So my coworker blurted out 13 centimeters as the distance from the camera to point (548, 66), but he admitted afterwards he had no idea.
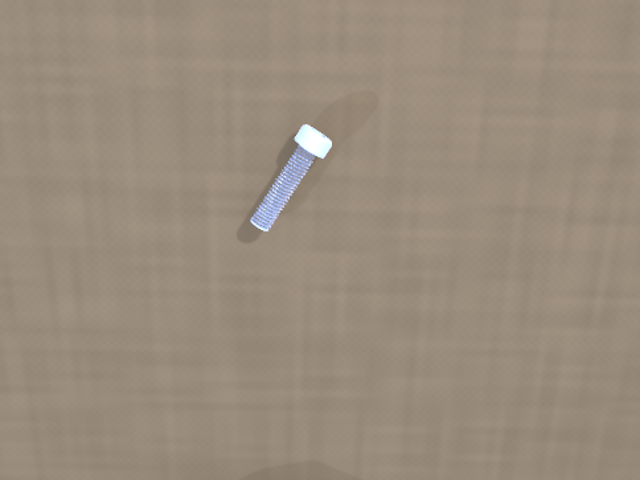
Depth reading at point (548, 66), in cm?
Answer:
17.8
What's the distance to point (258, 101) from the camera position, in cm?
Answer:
17.9
